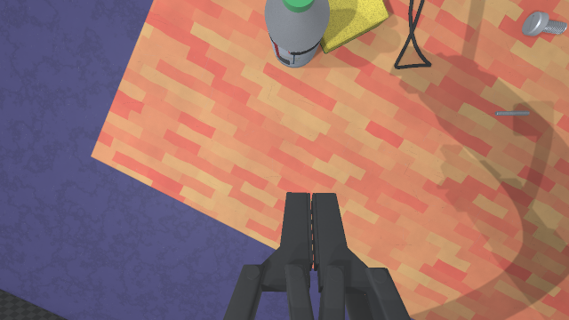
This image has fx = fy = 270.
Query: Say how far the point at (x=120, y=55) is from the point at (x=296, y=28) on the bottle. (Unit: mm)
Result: 1338
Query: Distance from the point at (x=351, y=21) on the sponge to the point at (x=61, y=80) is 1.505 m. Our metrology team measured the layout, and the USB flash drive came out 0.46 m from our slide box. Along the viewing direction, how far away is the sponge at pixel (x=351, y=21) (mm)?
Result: 368
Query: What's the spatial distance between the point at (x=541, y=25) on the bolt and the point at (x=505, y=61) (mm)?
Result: 56
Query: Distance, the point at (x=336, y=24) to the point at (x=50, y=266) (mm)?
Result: 1931
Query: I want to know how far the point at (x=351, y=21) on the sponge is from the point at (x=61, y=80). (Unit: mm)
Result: 1505
